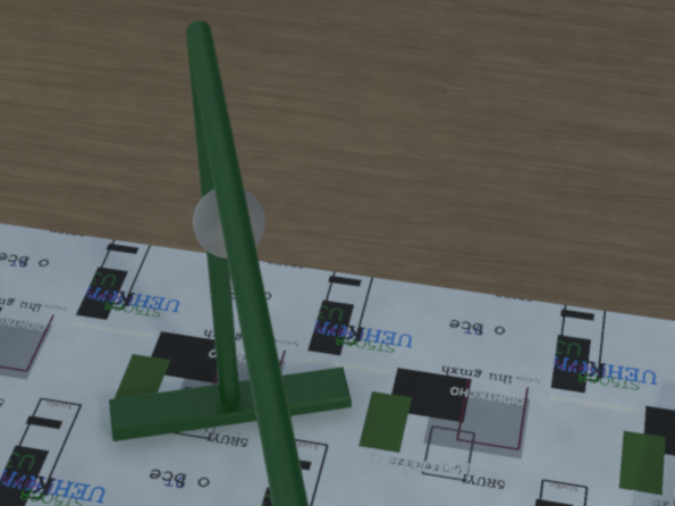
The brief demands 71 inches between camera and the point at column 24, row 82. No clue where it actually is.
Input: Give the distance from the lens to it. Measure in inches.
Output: ~93.3 inches
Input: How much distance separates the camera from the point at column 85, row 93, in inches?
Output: ~92.4 inches
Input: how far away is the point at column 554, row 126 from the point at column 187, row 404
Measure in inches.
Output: ~56.3 inches
